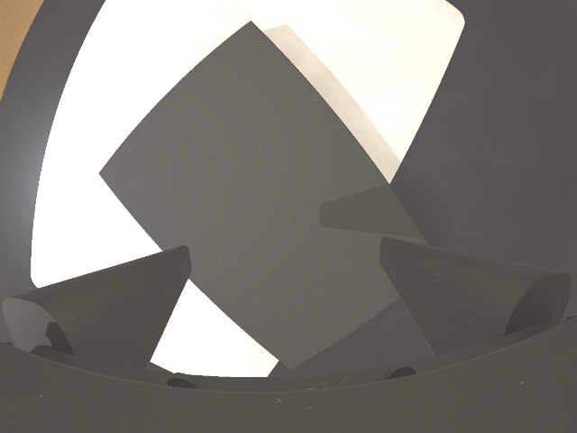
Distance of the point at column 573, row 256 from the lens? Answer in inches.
9.3
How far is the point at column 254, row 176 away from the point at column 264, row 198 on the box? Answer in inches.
0.6
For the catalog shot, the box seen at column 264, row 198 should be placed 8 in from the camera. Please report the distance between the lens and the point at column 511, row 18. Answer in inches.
6.6
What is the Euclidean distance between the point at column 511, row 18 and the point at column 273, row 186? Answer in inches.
11.7
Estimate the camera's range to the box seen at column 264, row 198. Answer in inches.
7.4
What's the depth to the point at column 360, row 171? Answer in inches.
7.2
